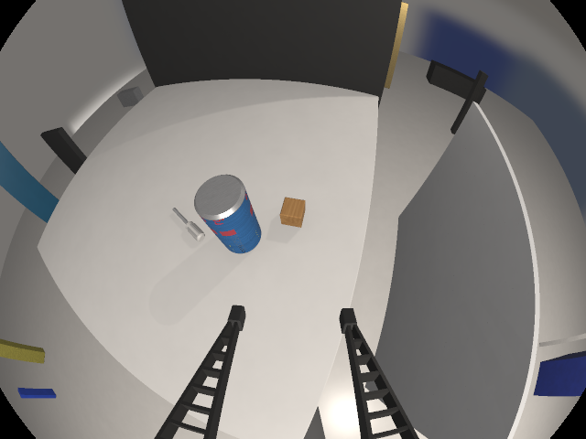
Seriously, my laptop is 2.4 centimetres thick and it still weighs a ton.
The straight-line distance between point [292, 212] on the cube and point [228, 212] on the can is 12 centimetres.
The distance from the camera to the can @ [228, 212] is 22.4 centimetres.
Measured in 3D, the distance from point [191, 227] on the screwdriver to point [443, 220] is 71.7 centimetres.
